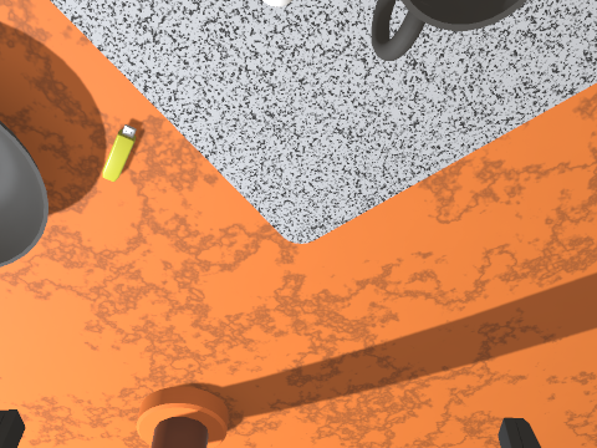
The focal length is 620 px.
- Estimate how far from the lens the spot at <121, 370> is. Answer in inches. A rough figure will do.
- It's roughly 23 in from the lens.
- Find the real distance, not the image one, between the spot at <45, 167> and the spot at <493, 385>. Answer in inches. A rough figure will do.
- roughly 18 in
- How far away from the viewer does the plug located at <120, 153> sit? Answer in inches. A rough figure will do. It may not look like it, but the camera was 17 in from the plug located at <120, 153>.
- The answer is 17 in.
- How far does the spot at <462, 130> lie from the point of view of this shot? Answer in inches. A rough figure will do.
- 17 in.
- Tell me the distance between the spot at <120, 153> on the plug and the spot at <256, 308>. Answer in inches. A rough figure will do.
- It comes to 7 in.
